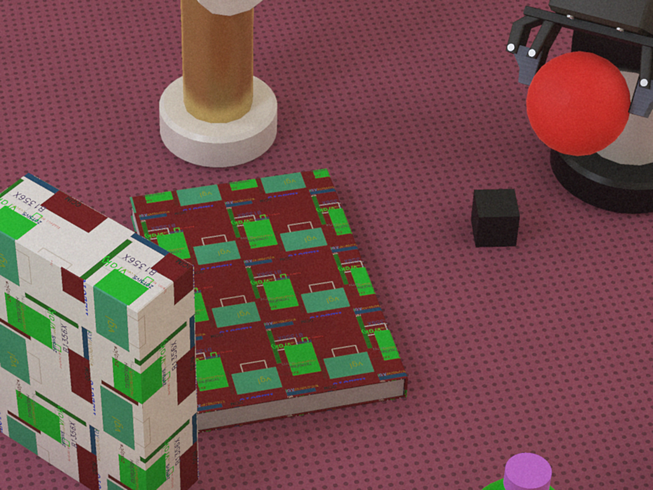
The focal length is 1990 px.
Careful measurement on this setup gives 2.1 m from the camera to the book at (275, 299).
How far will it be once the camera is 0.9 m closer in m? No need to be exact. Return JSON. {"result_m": 1.2}
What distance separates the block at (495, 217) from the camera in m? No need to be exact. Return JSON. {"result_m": 2.2}
